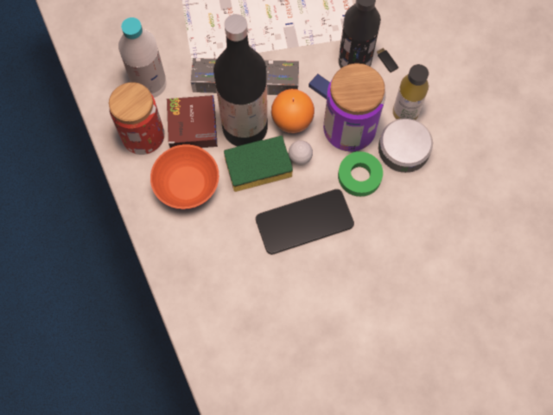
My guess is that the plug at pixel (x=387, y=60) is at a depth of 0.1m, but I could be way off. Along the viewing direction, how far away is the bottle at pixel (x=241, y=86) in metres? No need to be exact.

about 1.08m

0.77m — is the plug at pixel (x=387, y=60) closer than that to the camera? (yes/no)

no

